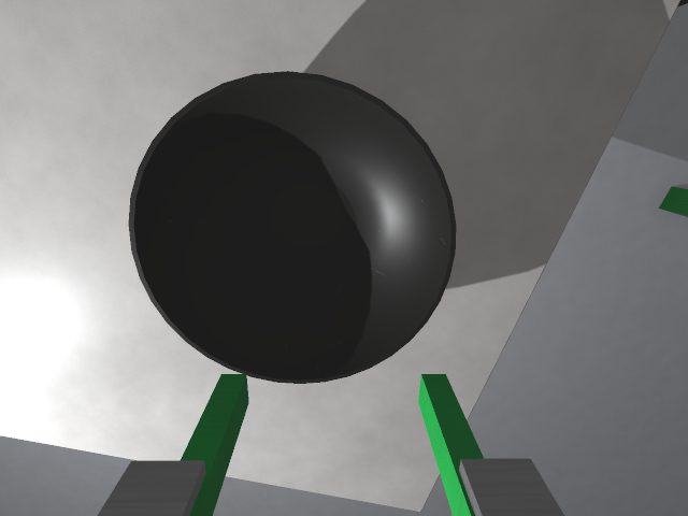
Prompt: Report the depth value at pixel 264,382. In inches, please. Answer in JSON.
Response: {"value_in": 12.4}

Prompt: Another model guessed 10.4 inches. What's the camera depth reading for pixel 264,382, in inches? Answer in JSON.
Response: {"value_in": 12.4}

